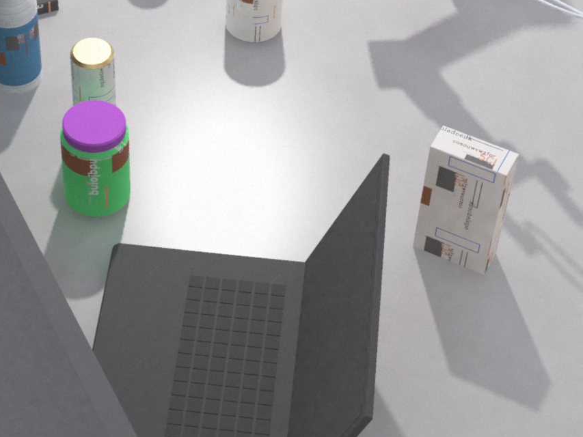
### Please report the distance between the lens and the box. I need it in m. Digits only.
1.9

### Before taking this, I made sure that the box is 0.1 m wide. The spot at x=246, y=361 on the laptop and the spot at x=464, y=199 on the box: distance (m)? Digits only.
0.3

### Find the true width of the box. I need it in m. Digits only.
0.1

